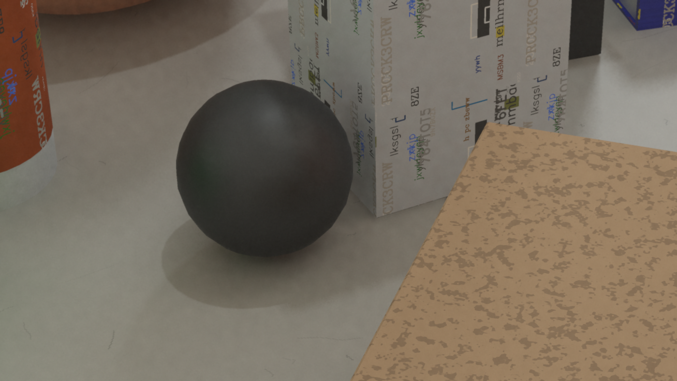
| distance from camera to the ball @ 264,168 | 537 mm |
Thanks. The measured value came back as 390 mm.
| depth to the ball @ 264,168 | 390 mm |
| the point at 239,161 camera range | 391 mm |
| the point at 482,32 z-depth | 414 mm |
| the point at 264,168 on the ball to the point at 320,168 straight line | 13 mm |
